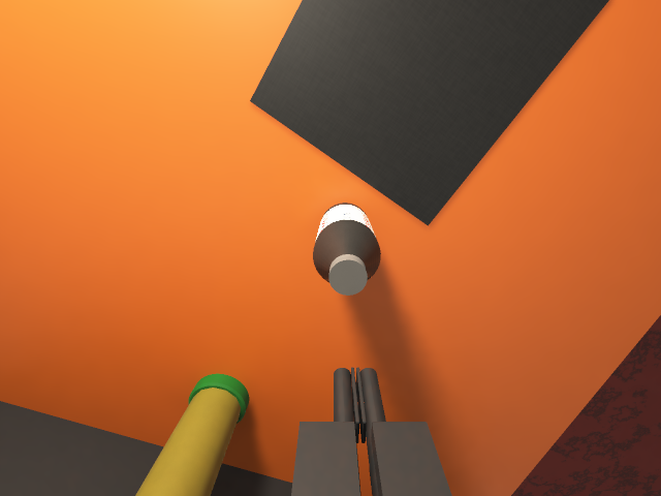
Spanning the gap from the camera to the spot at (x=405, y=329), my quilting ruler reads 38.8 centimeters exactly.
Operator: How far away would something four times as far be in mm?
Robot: It works out to 1552mm.
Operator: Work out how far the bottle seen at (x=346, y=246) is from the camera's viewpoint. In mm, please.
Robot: That's 224mm.
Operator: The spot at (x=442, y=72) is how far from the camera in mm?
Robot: The depth is 293mm.
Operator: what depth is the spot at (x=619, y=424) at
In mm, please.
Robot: Depth: 1315mm.
